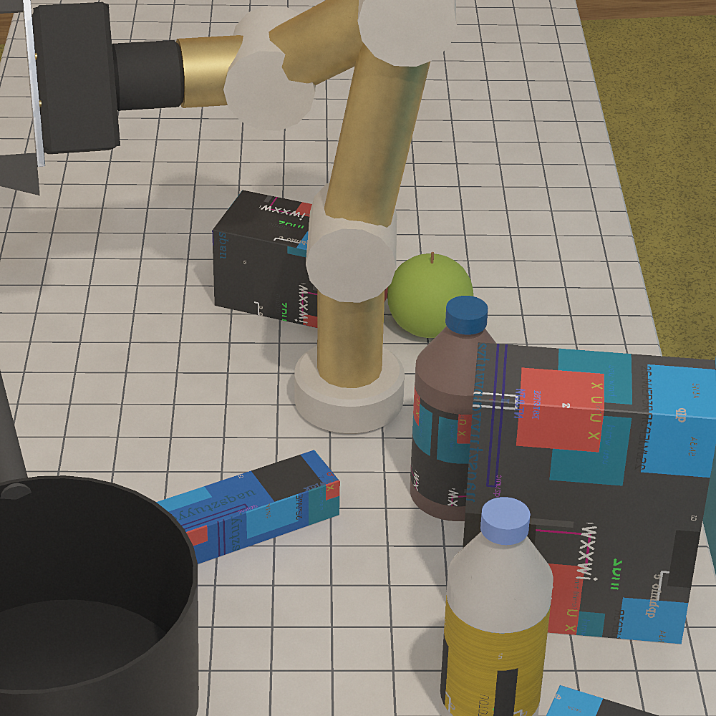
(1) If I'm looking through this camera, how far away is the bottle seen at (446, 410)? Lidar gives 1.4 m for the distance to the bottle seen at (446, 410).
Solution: 1.4 m
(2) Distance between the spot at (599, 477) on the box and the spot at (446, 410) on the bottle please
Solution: 0.16 m
